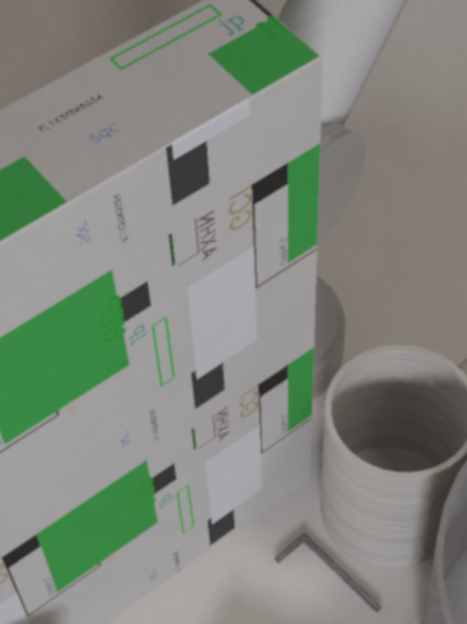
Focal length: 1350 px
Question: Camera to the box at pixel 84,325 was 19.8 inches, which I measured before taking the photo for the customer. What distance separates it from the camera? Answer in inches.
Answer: 19.8

